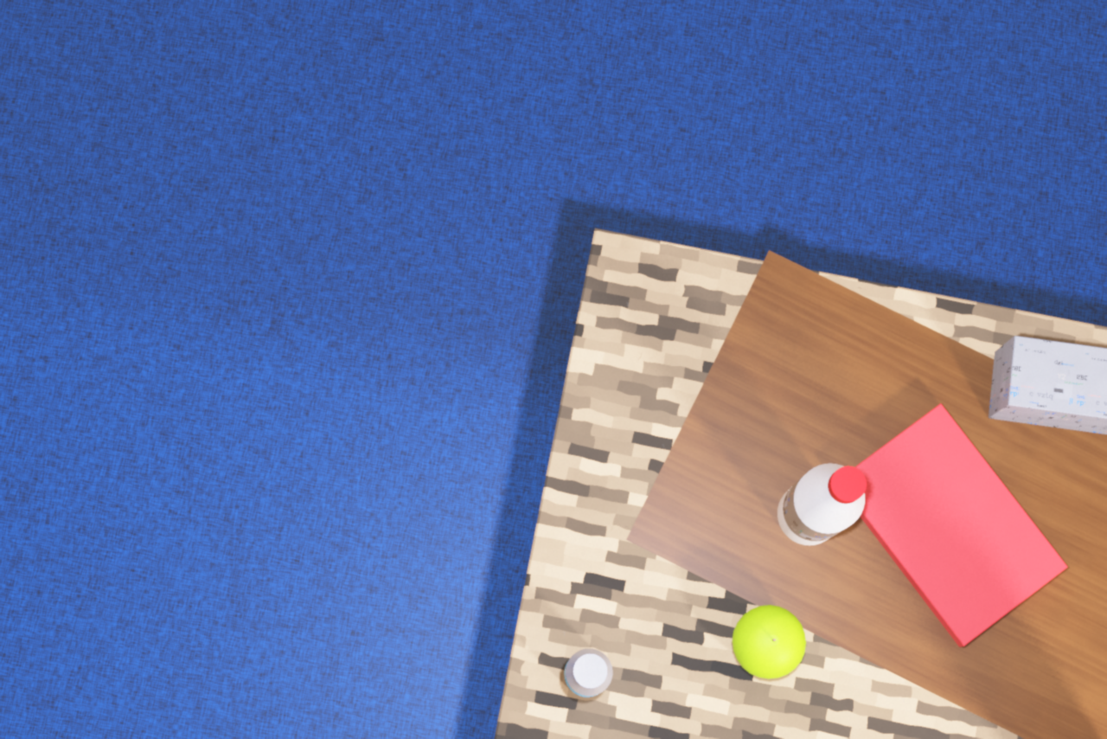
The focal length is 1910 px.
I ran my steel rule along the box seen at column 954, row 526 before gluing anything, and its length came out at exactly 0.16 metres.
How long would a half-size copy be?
0.08 metres
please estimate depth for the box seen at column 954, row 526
1.5 metres
